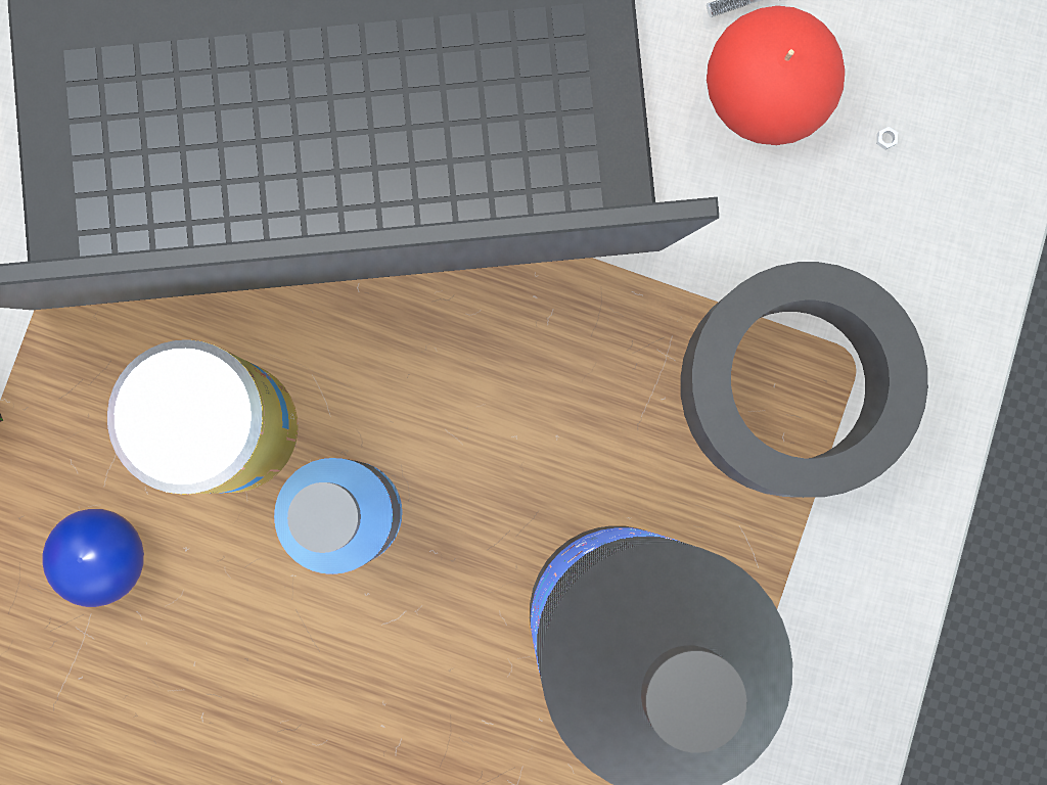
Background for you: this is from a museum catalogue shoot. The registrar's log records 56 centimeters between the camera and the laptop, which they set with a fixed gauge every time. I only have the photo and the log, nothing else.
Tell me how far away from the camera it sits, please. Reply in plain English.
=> The camera is 56 centimeters from the laptop.
